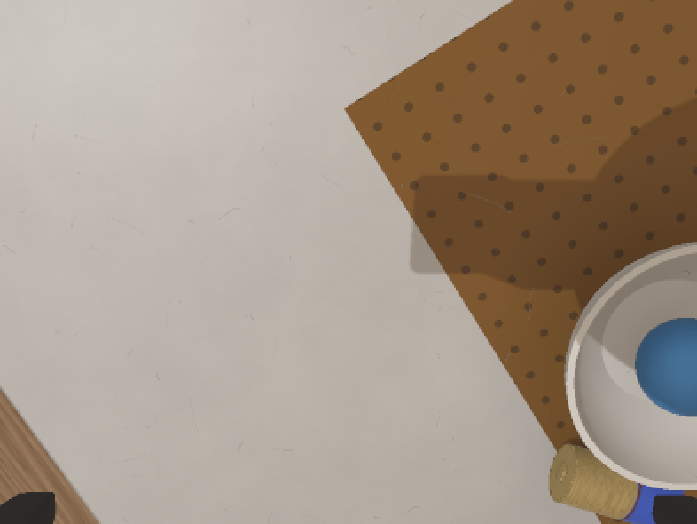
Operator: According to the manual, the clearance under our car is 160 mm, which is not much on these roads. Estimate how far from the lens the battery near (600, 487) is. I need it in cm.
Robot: Close to 38.7 centimeters.
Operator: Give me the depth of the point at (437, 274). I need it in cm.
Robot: About 38.1 centimeters from the camera.
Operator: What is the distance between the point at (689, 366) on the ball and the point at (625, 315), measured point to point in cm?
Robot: approx 3.9 centimeters
